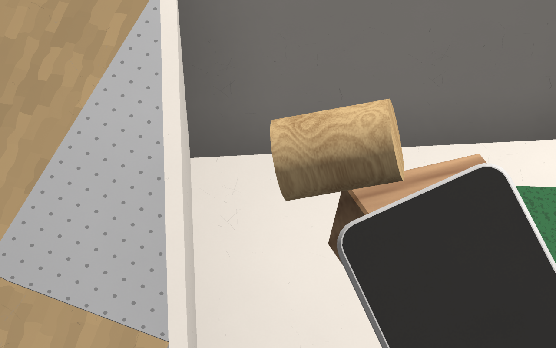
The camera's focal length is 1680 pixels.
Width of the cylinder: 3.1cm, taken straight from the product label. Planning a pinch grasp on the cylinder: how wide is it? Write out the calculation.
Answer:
True size ≈ 3.1 cm (from the question)
There's nothing to calculate: the width is 3.1 cm.
